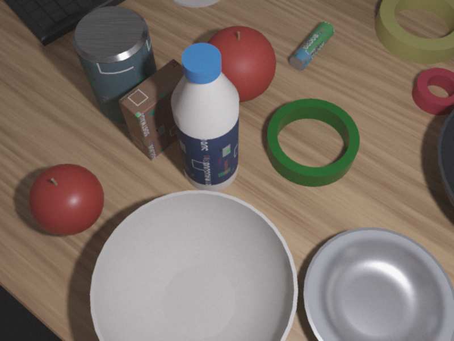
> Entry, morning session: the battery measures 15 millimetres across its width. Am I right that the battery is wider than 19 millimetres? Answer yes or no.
No
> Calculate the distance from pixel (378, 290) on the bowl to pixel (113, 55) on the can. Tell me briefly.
Straight line: 243 millimetres.
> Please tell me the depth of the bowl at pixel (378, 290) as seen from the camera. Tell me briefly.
324 millimetres from the camera.
